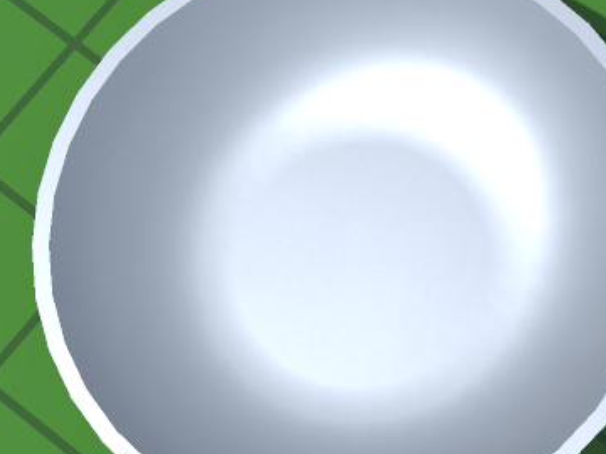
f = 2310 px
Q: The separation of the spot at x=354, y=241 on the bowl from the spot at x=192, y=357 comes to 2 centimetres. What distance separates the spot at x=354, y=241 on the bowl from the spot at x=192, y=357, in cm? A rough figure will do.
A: 2 centimetres
